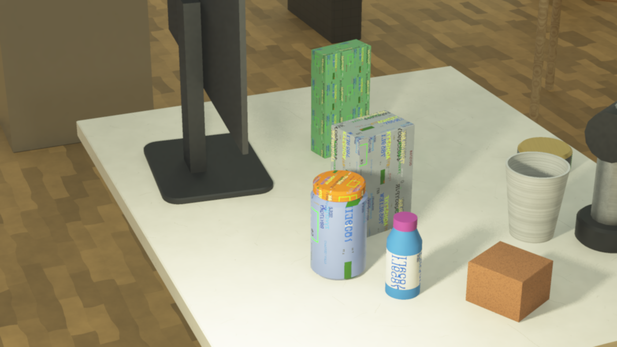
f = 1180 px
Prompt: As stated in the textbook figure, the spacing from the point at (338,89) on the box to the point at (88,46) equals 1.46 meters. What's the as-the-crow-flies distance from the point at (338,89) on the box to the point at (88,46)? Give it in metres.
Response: 1.46

